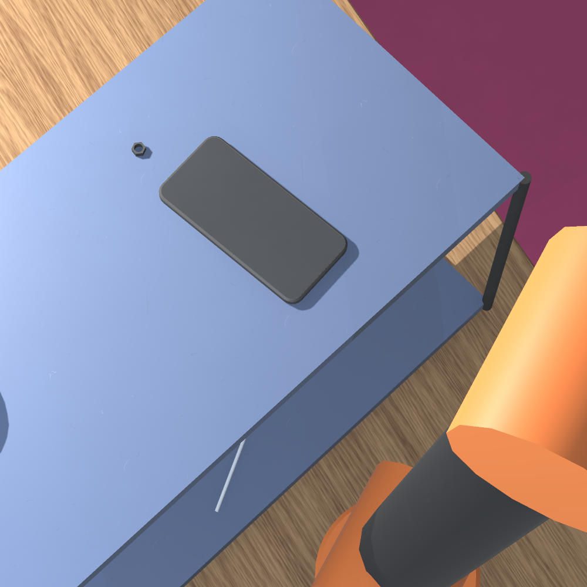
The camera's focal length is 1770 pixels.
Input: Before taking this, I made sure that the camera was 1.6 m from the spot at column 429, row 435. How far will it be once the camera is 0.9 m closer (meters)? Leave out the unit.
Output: 0.7
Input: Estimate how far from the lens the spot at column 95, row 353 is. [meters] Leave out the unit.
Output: 1.32
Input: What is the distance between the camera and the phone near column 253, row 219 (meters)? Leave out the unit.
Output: 1.35
